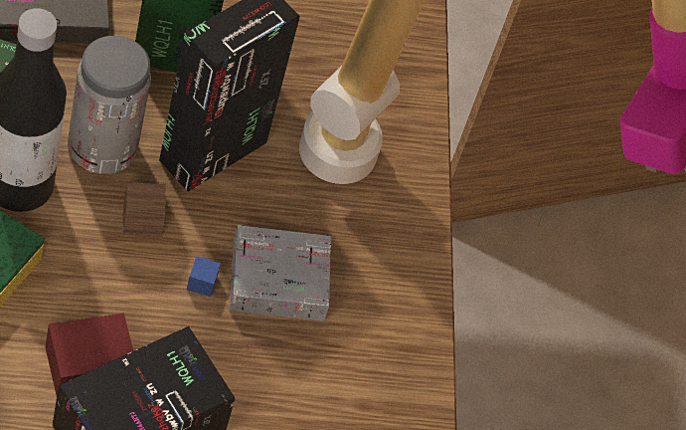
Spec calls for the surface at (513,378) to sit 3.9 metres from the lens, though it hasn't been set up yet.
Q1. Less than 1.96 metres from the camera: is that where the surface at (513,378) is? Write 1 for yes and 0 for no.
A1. 0

